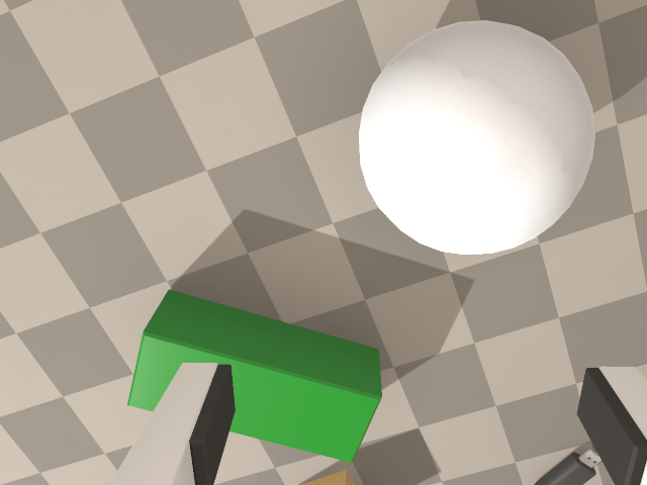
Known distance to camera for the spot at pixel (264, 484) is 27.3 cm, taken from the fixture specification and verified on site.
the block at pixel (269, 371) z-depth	20.5 cm
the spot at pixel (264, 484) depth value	27.3 cm
